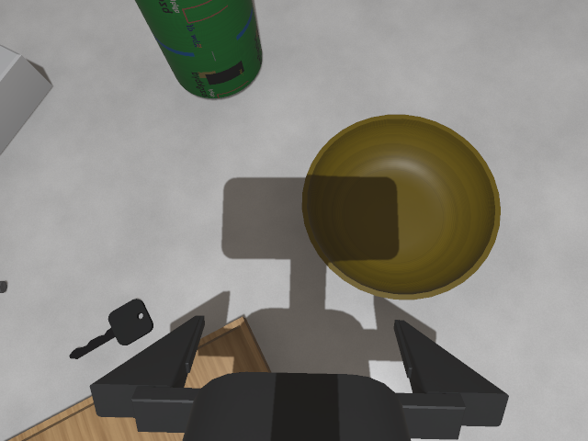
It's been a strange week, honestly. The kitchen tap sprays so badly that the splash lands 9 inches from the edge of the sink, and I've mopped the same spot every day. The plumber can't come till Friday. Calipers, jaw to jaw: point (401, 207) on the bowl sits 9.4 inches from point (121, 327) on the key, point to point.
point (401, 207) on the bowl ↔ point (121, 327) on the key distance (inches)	9.4
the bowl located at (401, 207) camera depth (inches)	14.3
